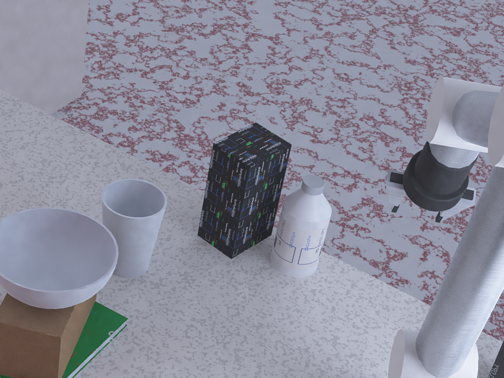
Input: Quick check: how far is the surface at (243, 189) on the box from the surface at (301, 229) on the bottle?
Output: I get 0.3 feet.
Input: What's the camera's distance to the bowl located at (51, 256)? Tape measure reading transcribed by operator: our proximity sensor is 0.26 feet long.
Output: The bowl located at (51, 256) sits about 4.4 feet away.
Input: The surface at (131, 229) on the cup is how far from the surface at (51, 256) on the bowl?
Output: 0.4 feet
